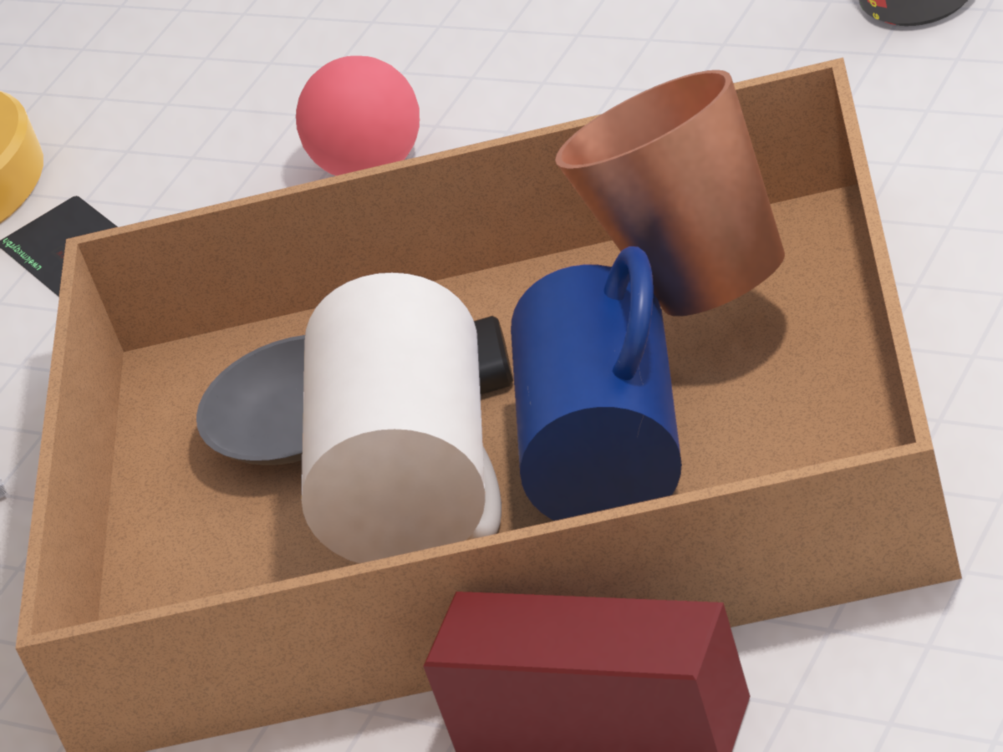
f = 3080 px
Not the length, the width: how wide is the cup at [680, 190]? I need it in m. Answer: Around 0.08 m
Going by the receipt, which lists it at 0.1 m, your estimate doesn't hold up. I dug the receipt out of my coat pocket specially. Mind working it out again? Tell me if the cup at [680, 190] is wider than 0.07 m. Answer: Yes
